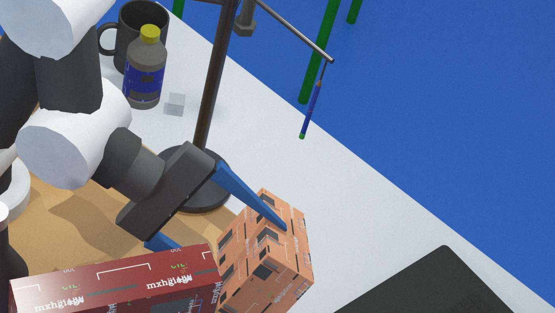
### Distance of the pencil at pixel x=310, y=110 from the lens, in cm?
About 122.1 centimeters.

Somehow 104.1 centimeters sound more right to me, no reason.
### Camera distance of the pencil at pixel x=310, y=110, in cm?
About 122.1 centimeters.

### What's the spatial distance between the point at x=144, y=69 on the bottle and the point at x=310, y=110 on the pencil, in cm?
About 39.8 centimeters.

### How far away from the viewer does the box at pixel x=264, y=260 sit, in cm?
About 118.6 centimeters.

